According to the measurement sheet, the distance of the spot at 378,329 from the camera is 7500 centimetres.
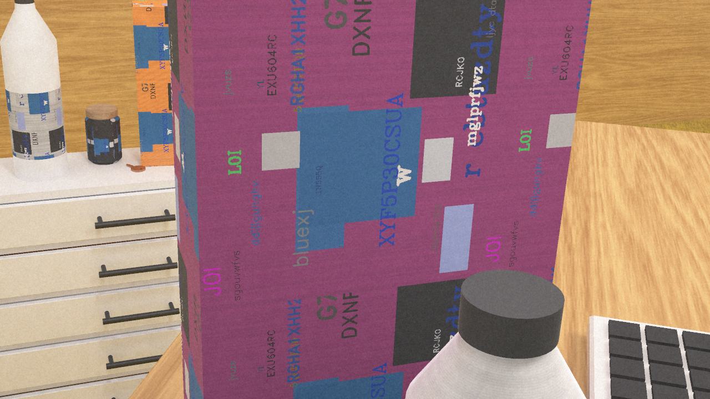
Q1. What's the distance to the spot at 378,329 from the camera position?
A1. 7500 centimetres can't be right. It looks like about 35.6 centimetres.

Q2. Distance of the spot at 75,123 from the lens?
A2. About 278.2 centimetres.

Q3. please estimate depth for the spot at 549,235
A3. 36.6 centimetres, roughly.

